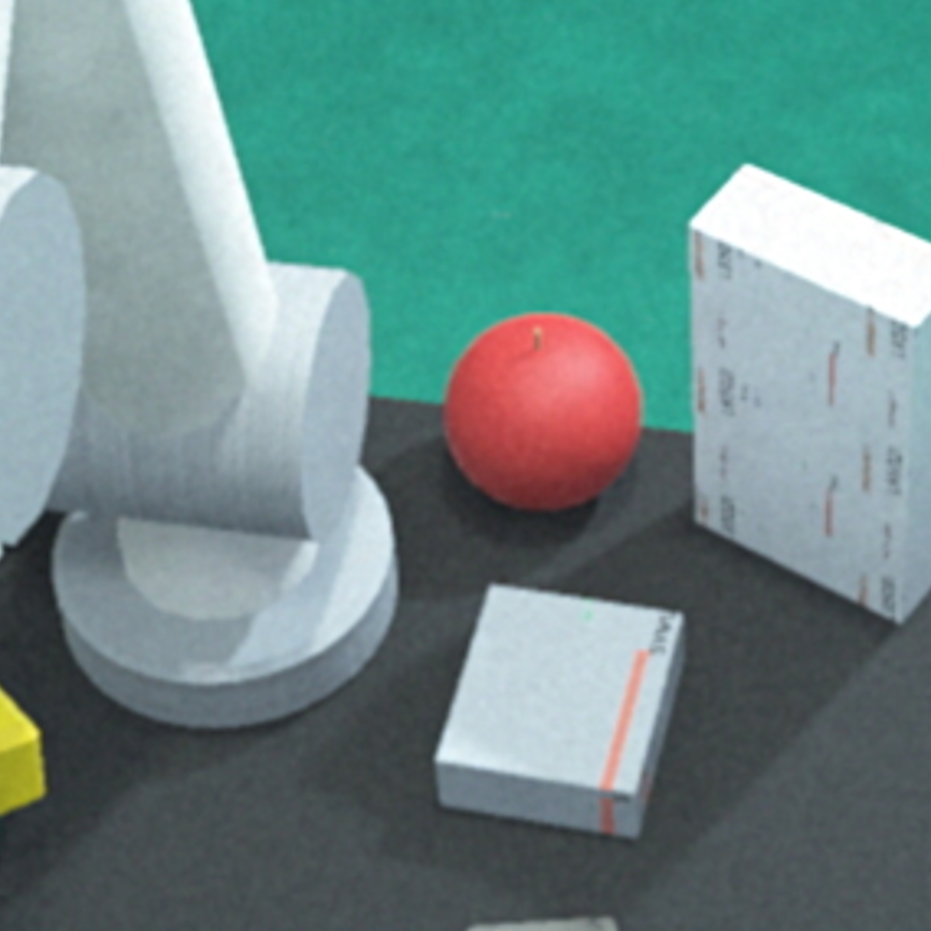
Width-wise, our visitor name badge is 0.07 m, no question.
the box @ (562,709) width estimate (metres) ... 0.08
